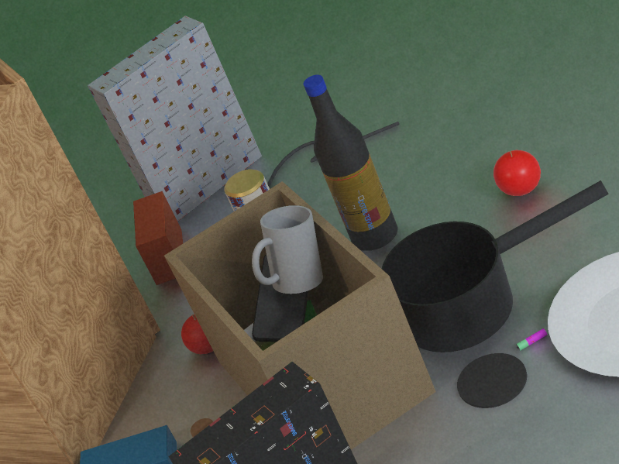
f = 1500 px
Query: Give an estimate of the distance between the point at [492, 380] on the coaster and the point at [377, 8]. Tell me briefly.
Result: They're about 3.4ft apart.
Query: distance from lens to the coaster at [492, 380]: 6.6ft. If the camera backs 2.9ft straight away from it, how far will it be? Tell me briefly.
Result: It works out to 9.5ft.
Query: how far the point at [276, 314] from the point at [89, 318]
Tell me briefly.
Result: Straight line: 0.9ft.
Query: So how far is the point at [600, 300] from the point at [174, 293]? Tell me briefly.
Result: Straight line: 2.3ft.
